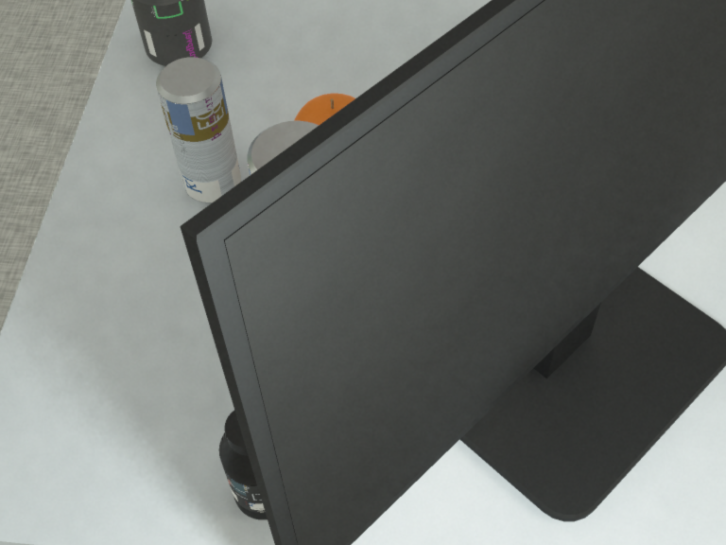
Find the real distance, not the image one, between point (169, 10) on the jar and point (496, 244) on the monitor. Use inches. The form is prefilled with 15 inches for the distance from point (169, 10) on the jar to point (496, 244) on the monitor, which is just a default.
22 inches.
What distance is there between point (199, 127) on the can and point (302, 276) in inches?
19 inches.
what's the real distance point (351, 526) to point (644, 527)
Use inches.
10 inches.
